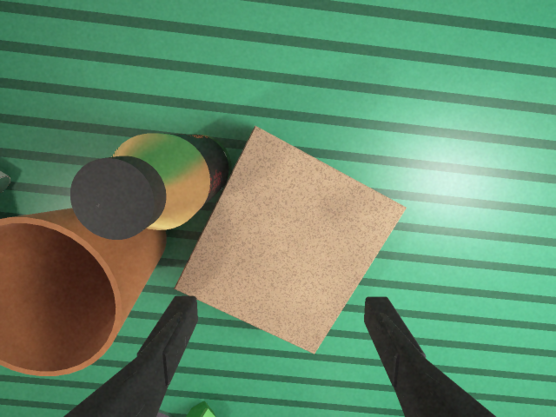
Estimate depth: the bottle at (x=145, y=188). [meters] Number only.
0.114
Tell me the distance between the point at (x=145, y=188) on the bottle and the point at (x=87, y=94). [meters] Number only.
0.175
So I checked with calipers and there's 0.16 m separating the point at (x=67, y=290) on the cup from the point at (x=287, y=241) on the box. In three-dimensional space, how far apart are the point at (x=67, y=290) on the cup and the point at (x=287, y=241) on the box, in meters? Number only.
0.16
